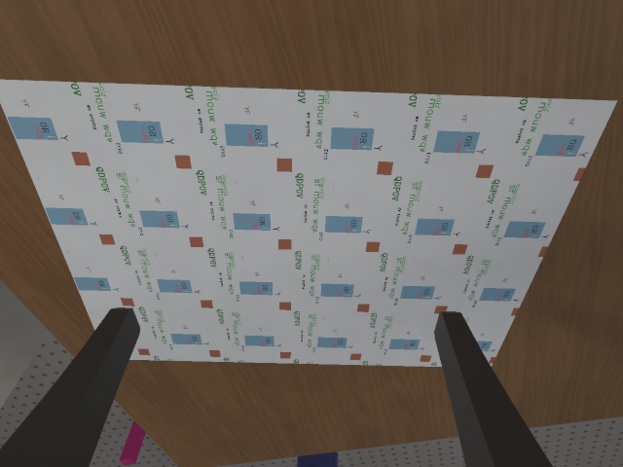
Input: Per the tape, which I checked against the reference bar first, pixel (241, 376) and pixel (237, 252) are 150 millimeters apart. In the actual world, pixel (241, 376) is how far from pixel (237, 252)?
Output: 150 millimeters
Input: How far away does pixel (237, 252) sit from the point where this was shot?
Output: 301 millimeters
